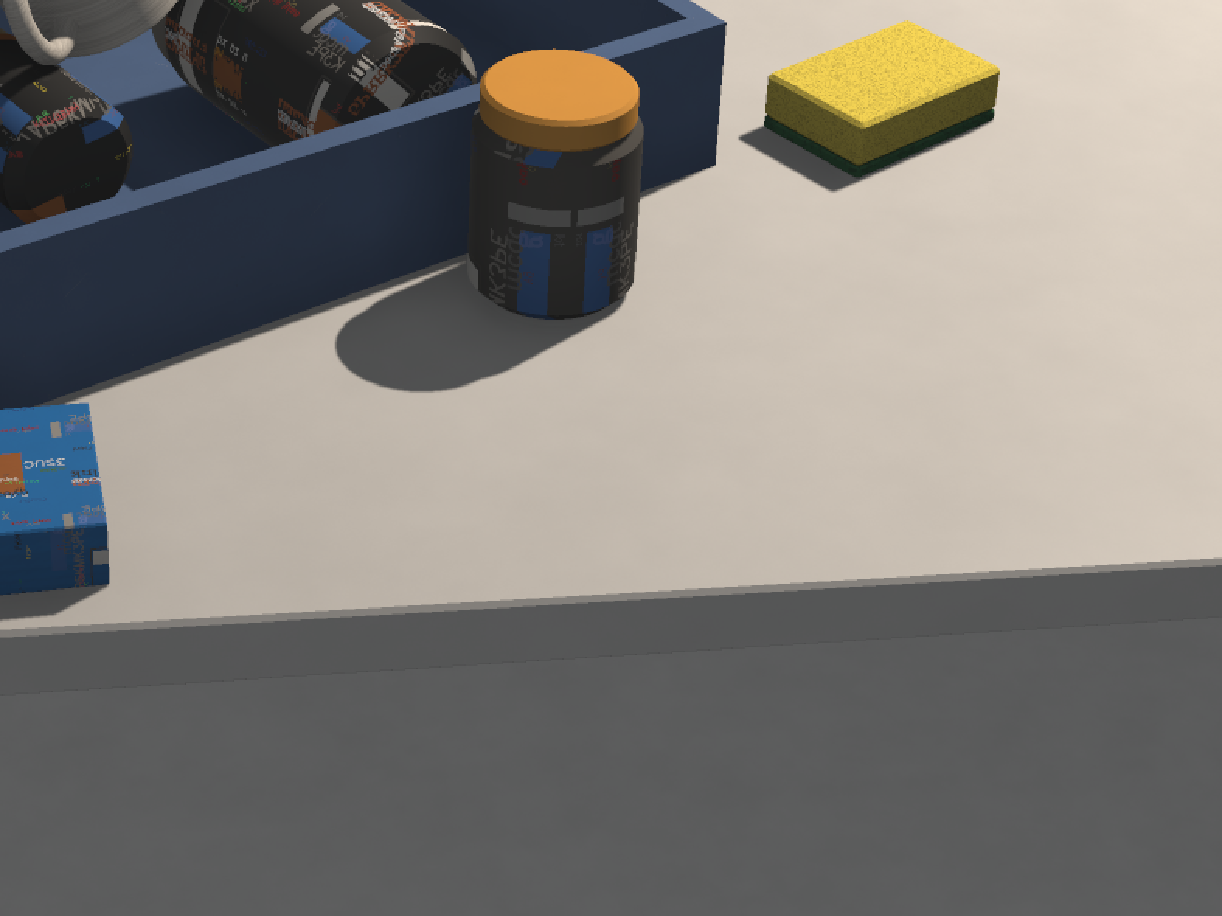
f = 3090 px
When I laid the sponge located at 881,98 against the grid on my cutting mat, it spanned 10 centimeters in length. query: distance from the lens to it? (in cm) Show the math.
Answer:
Real span = 10.0 cm (your figure)
Edge pixels: (783, 137), (984, 59)
Span in pixels = √((984 - 783)² + (137 - 59)²) = 216 px
Distance from the camera = focal length · real span / span in pixels = 3090 · 10.0 / 216 = 143.1 cm
